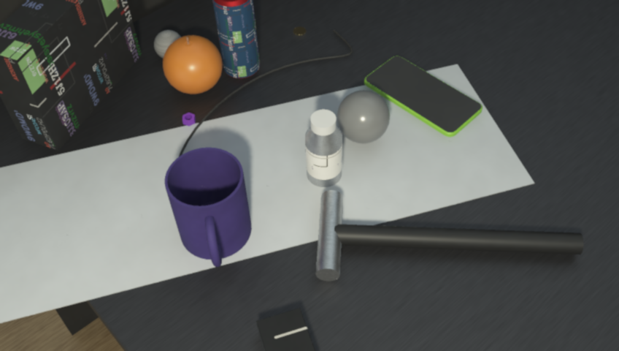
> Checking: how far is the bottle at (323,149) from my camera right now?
81.5 centimetres.
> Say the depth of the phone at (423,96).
95.6 centimetres.
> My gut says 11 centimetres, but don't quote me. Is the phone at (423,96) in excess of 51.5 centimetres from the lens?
Yep.
